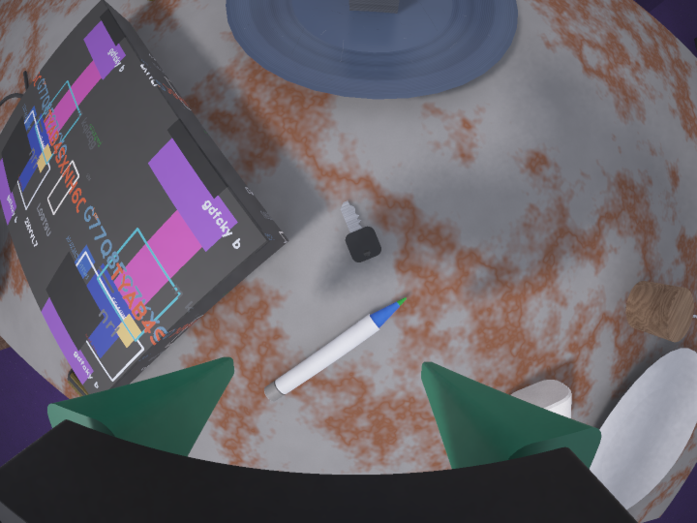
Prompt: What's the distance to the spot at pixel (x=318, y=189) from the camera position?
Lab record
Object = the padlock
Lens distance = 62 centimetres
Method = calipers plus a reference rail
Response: 18.9 centimetres

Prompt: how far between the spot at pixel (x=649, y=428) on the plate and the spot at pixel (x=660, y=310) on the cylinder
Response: 15.6 centimetres

